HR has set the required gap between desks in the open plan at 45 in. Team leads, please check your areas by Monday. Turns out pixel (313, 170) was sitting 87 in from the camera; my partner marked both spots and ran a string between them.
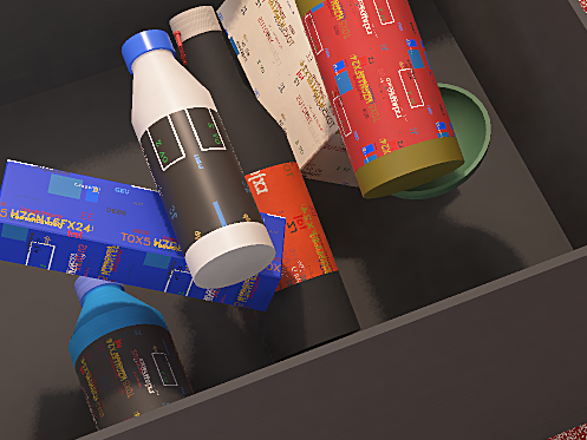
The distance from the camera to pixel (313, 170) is 87 in.
